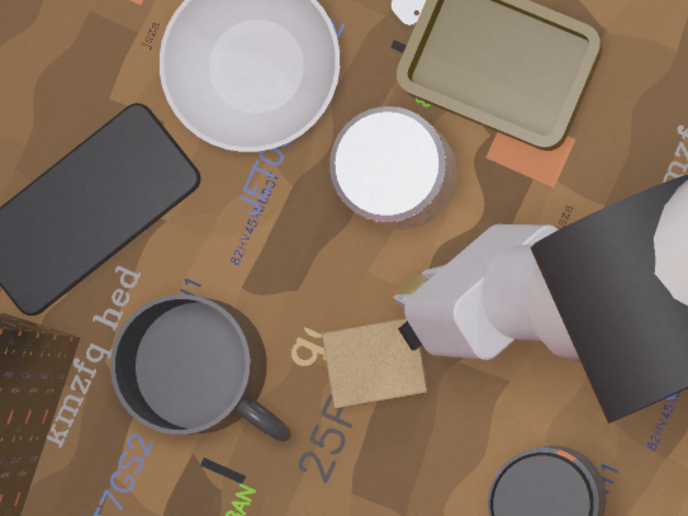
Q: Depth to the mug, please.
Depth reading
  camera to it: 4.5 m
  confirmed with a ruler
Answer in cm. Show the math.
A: Distance ≈ 450.0 cm (your figure)
Answer: 450.0 cm
